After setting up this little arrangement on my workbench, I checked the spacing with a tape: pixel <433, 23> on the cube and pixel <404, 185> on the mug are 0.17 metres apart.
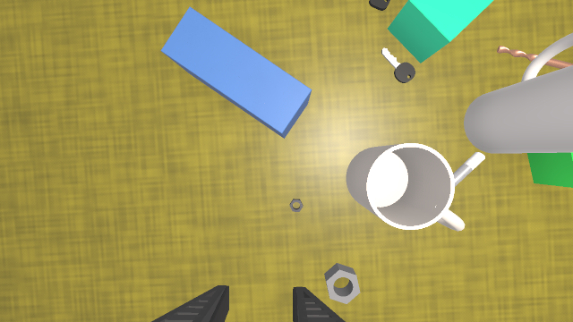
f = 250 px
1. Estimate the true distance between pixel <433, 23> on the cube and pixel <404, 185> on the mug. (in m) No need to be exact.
I get 0.17 metres.
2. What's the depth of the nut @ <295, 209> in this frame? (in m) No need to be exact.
That's 0.3 metres.
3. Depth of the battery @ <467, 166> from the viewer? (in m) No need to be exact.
0.29 metres from the camera.
